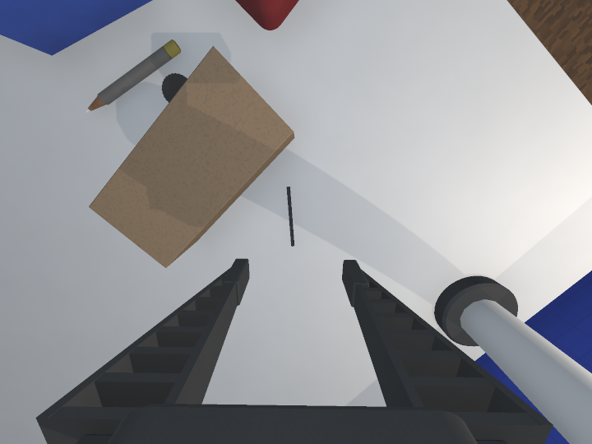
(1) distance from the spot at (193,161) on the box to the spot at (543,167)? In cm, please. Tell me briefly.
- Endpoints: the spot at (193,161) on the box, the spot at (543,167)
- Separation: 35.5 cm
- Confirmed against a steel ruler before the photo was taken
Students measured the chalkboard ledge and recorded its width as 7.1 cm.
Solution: I get 35.5 cm.
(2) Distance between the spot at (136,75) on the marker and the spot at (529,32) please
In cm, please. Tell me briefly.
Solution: It comes to 37.2 cm.
